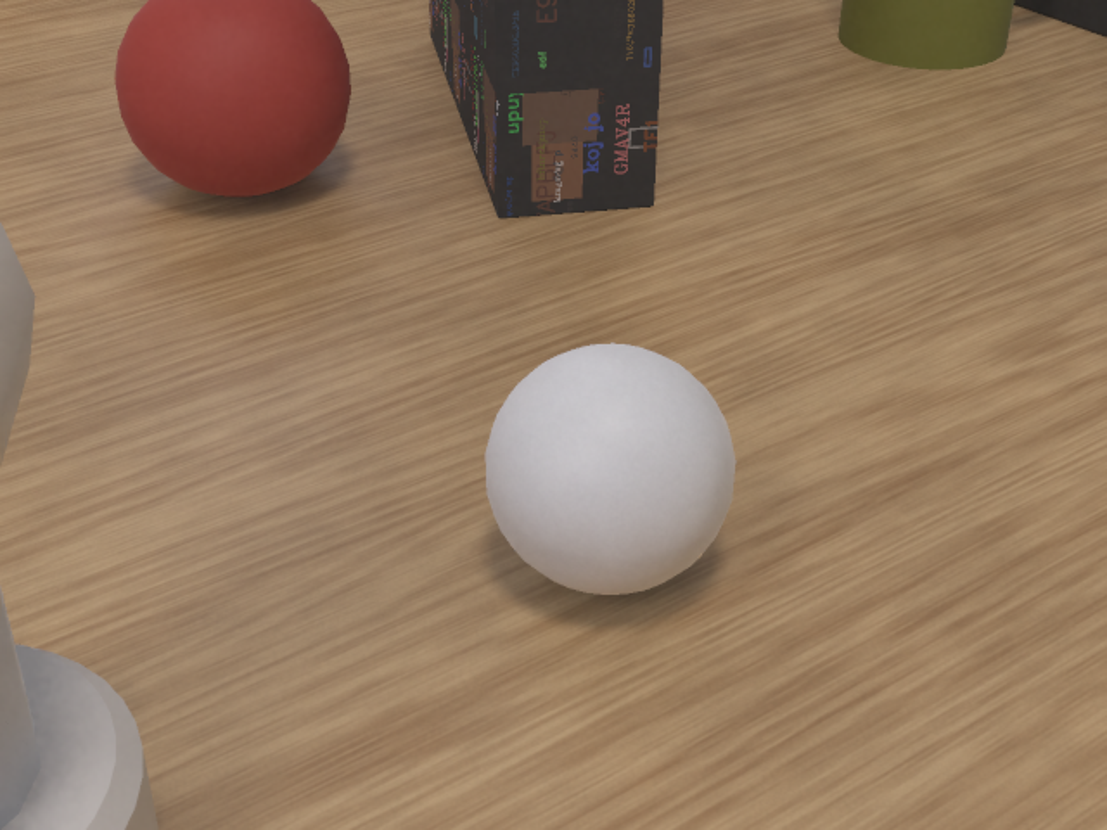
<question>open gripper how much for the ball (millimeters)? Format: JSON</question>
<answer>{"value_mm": 54}</answer>
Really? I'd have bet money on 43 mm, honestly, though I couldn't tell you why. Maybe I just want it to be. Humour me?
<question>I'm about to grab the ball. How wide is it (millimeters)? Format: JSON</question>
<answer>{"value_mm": 54}</answer>
